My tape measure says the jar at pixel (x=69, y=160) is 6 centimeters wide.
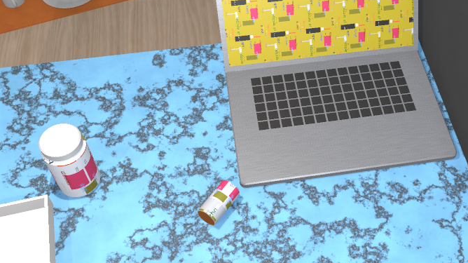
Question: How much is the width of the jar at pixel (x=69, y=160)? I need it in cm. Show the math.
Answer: True size ≈ 6.0 cm (given)
There's nothing to calculate: the width is 6.0 cm.
